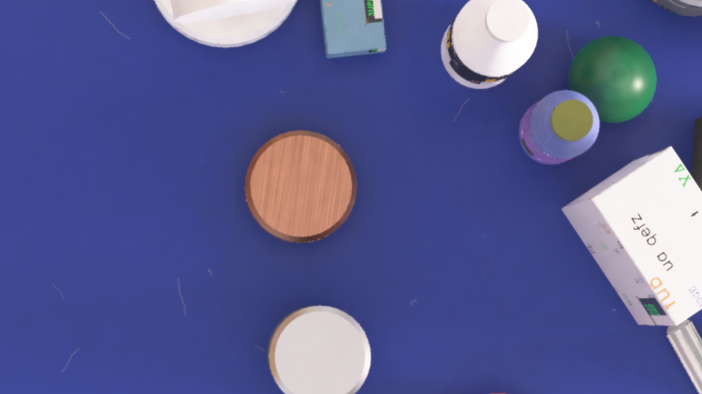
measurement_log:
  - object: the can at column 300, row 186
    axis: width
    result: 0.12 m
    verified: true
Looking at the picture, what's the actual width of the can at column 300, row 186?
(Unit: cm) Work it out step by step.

Actual size = 12.0 cm, as given
Answer: 12.0 cm
